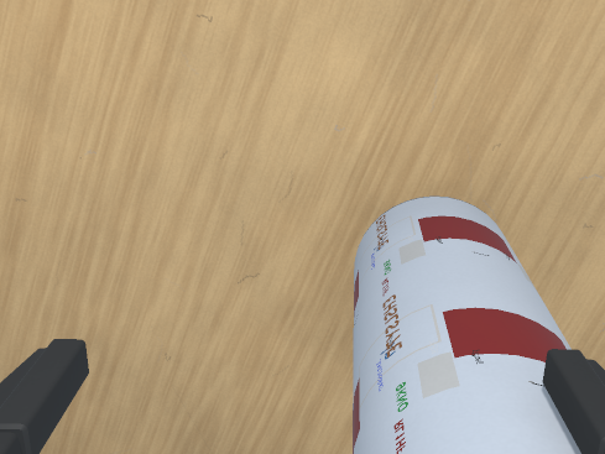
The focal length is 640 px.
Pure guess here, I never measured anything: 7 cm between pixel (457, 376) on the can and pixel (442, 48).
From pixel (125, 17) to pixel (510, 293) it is 14.2 cm.
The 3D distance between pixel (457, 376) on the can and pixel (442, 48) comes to 11.7 cm.
